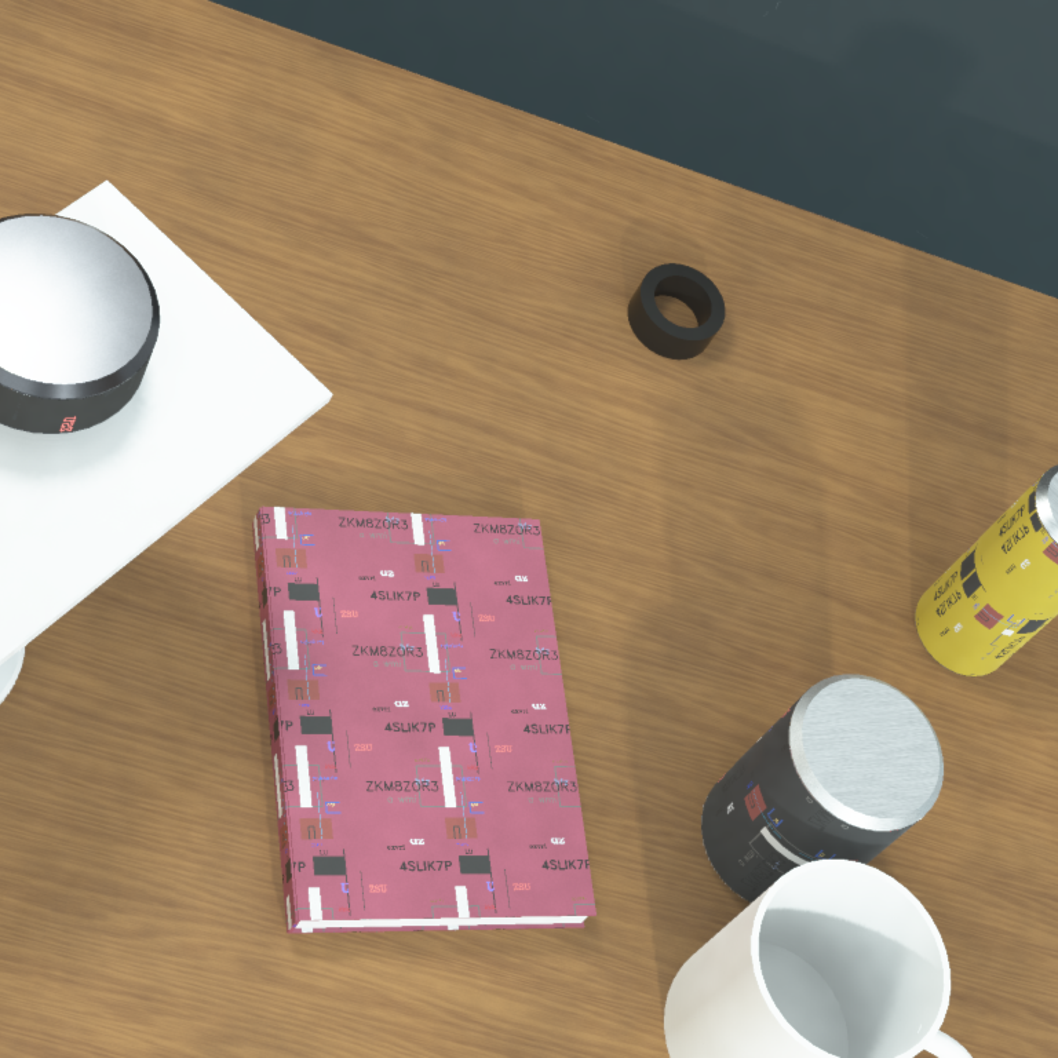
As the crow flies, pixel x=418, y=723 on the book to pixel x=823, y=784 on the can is 18.6 cm.
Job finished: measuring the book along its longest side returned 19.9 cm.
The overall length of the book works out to 19.9 cm.
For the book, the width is 14 cm.
